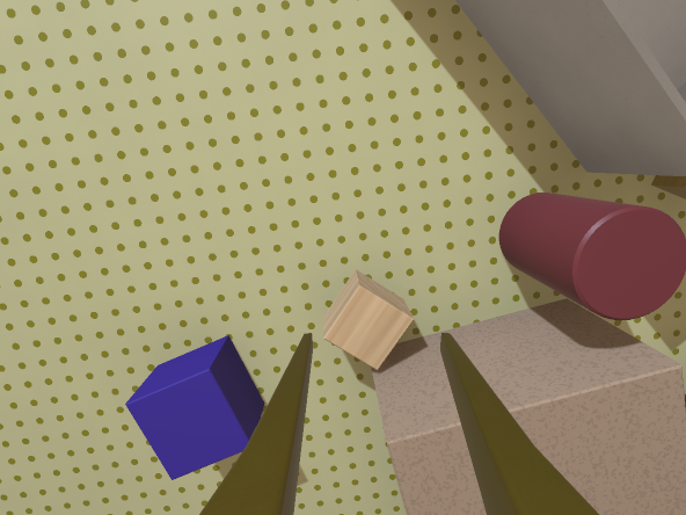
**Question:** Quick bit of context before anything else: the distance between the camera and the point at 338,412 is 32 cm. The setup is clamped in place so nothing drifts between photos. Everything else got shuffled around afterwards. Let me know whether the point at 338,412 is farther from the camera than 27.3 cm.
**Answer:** yes

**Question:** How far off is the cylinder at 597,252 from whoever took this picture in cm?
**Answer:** That's 20.1 cm.

